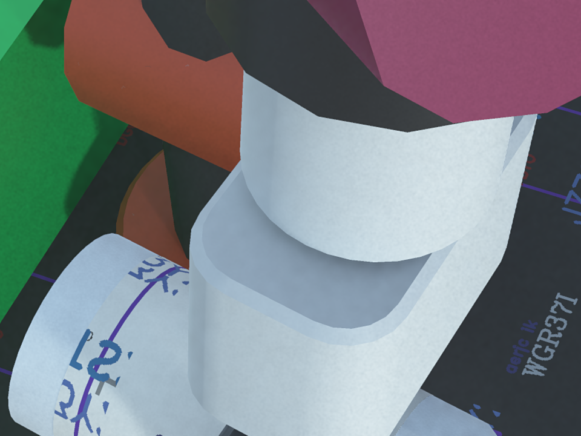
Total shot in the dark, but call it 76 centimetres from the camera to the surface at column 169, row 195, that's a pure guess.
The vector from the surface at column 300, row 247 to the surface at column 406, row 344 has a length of 3.2 centimetres.
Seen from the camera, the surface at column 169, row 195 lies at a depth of 98.7 centimetres.
